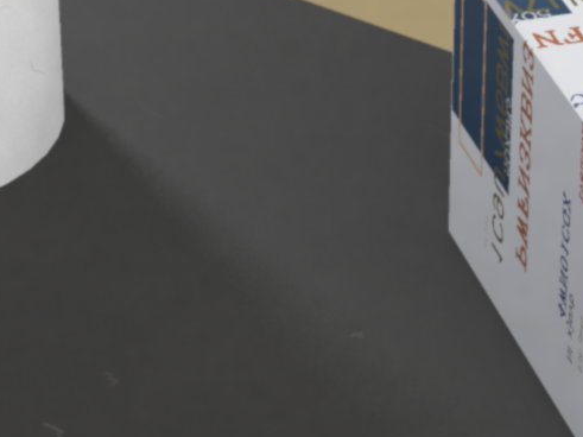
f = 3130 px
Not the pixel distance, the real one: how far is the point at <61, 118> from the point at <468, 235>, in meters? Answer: Approx. 0.095 meters.
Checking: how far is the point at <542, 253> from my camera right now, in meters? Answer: Approx. 0.54 meters.
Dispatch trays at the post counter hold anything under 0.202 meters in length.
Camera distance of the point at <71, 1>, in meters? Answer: Approx. 0.676 meters.
